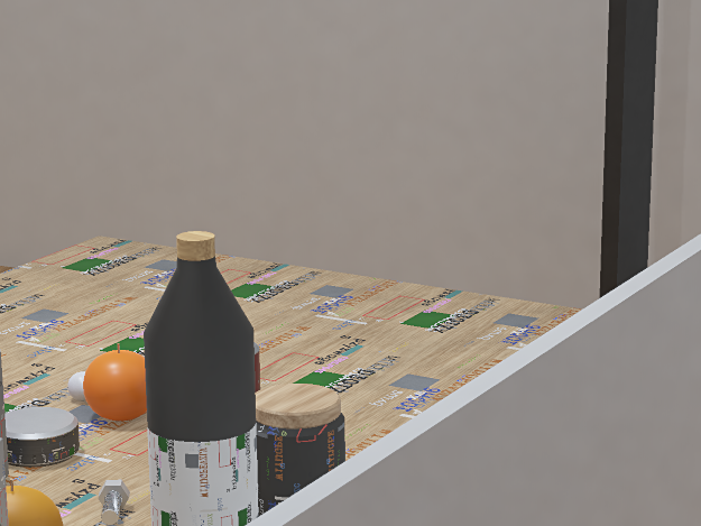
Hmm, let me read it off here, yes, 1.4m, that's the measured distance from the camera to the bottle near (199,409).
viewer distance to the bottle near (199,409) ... 1.4m
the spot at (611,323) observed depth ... 1.51m
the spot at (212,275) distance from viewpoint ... 1.4m
